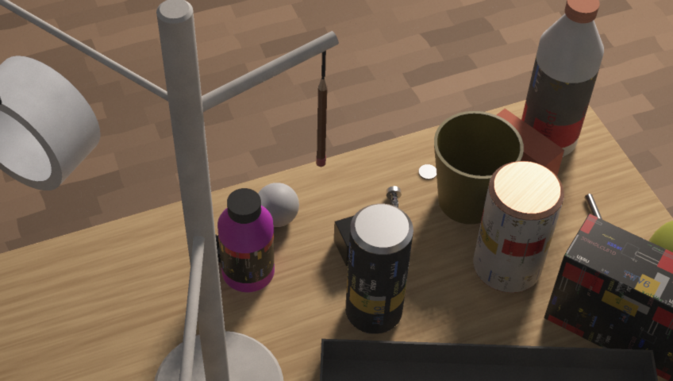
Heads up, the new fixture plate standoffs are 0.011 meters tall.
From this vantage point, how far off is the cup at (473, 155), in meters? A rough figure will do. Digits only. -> 1.11
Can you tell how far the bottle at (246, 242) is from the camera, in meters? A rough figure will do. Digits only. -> 0.99
